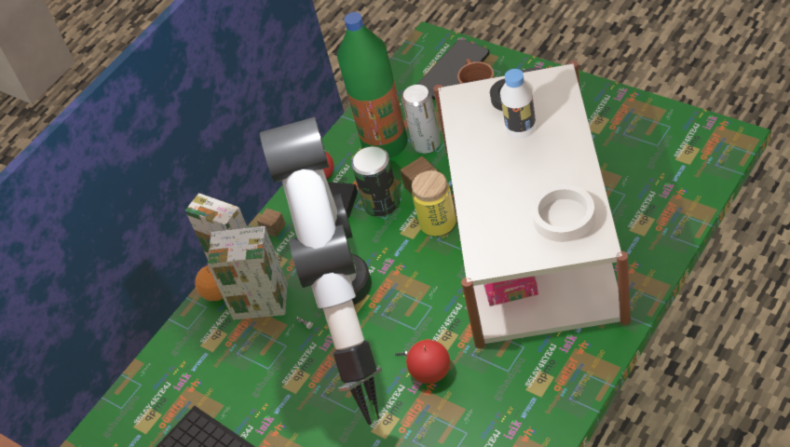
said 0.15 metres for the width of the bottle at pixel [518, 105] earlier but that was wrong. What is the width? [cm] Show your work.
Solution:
Depth ≈ 202.9 cm
Opposite edges: (502, 105), (533, 101)
Apparent size = √((533 - 502)² + (105 - 101)²) = 31 px
Focal length ≈ 1260 px
Real size = depth · apparent size / focal length = 202.9 · 31 / 1260 = 5.0 cm
